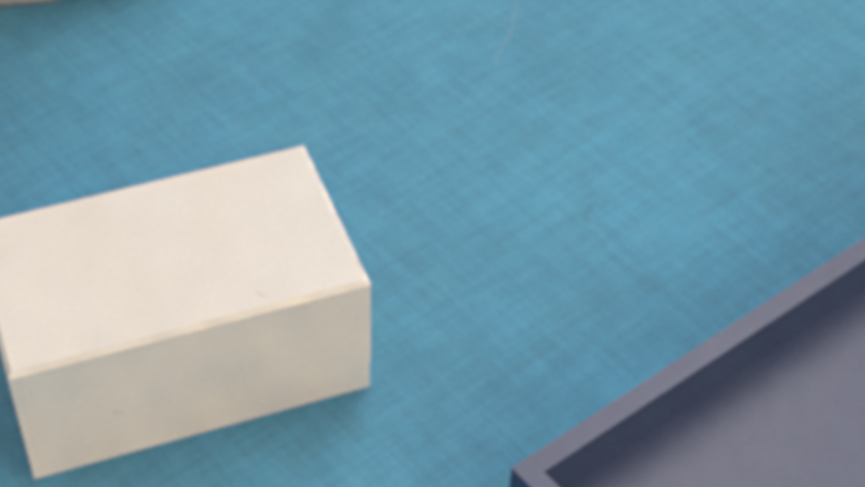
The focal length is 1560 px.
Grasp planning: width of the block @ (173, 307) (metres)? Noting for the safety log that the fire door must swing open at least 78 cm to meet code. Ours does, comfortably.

0.061 m

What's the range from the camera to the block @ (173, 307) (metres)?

0.258 m

